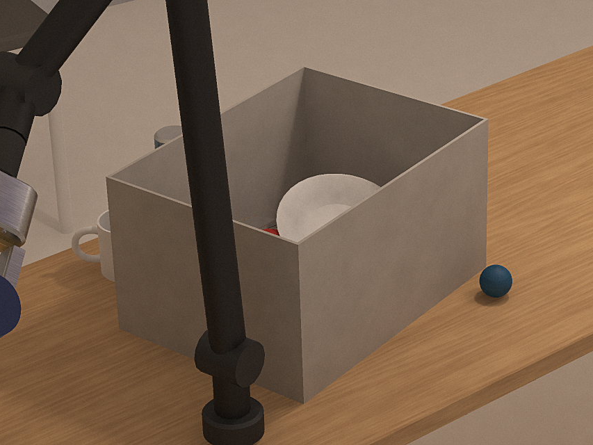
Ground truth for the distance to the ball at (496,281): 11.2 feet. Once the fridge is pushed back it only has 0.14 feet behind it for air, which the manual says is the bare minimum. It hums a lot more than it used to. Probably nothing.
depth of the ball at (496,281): 11.2 feet
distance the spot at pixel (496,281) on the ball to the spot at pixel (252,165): 1.6 feet
